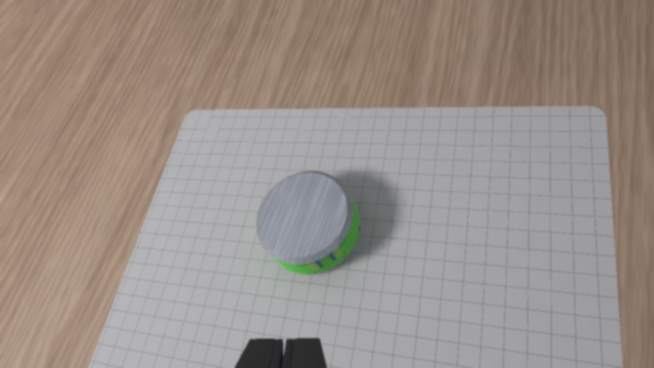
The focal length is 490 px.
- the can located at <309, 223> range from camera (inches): 15.6
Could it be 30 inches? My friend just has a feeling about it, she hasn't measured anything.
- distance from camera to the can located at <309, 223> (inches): 15.6
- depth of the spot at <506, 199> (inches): 15.6
